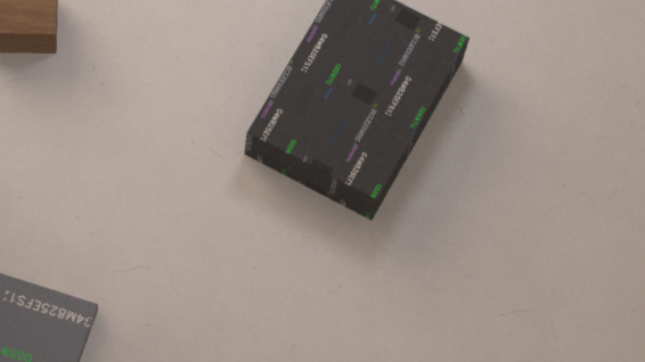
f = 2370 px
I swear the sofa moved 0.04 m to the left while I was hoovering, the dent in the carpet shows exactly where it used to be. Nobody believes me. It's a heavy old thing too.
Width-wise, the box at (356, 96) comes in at 0.16 m.
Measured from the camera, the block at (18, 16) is 2.47 m away.
